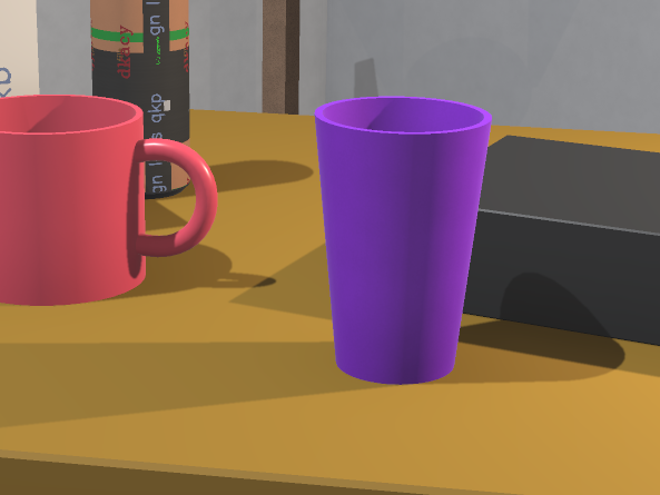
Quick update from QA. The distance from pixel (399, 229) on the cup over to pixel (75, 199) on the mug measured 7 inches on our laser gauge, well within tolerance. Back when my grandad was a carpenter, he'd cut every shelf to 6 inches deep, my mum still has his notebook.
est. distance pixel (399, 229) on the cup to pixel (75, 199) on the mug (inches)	7
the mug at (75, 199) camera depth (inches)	28
